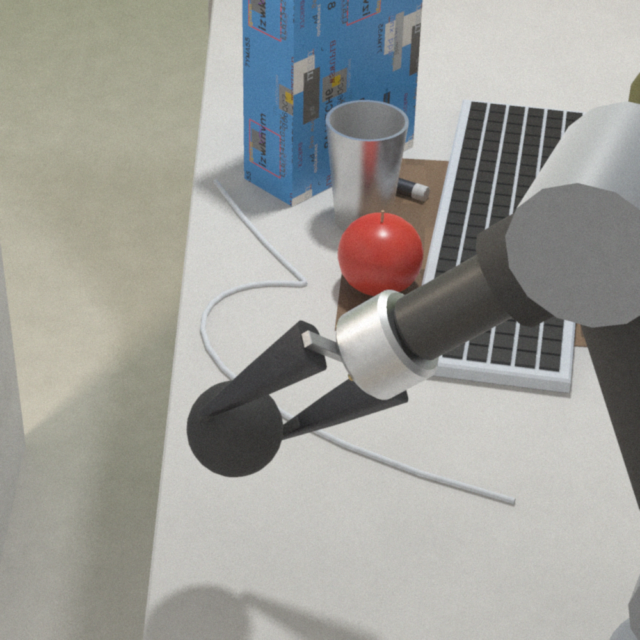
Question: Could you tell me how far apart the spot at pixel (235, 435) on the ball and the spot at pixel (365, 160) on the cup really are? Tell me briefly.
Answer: Estimated: 422 millimetres.

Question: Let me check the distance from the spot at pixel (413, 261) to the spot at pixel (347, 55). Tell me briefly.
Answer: Estimated: 219 millimetres.

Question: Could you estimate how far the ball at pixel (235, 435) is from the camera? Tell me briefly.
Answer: Estimated at 968 millimetres.

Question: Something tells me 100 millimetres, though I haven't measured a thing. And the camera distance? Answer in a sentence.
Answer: I'd say 968 millimetres.

